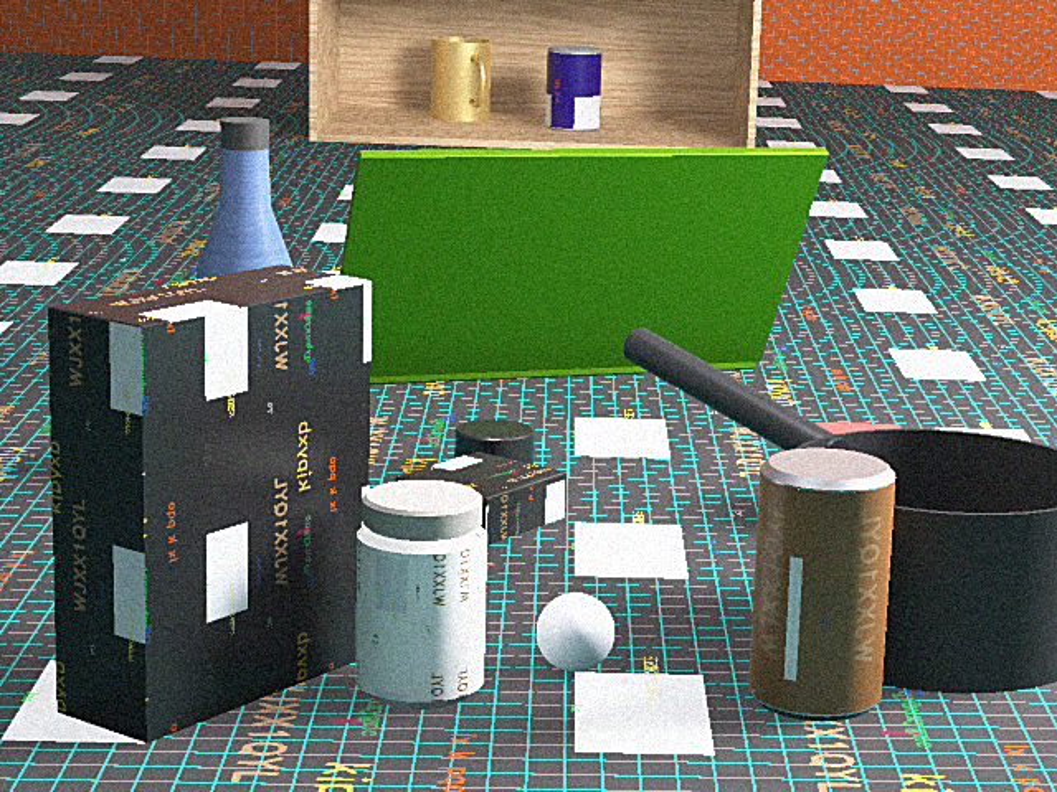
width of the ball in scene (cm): 3.8
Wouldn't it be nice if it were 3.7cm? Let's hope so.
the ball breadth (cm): 3.8
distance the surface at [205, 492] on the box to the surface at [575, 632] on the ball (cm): 20.3
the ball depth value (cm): 117.9
